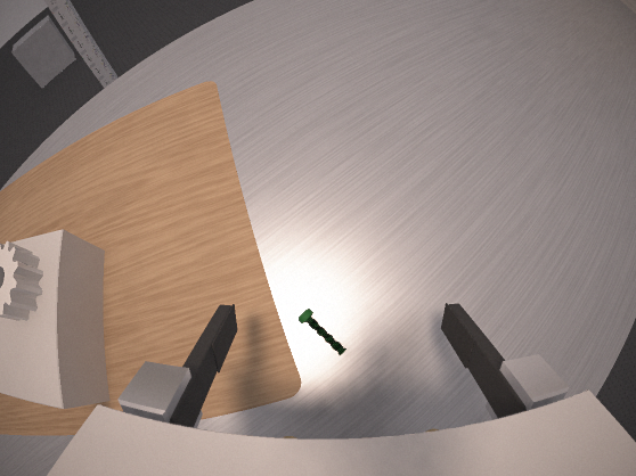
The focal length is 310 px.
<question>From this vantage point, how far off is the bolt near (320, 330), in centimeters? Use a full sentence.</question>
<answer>Measured from the camera, the bolt near (320, 330) is 16.9 cm away.</answer>
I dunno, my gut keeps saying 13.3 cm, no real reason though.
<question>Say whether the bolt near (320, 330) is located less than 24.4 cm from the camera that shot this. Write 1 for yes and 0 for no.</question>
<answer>1</answer>
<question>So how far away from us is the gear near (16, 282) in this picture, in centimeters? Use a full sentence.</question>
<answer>Measured from the camera, the gear near (16, 282) is 11.4 cm away.</answer>
